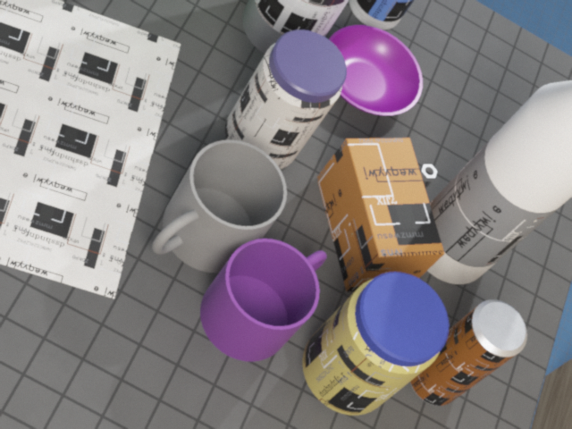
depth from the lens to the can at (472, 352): 104 cm.
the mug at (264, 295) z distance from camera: 112 cm.
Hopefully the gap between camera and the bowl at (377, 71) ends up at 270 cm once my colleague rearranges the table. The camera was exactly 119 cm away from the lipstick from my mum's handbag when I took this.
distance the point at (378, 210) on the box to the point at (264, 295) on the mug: 13 cm.
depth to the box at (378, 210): 112 cm.
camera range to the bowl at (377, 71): 130 cm.
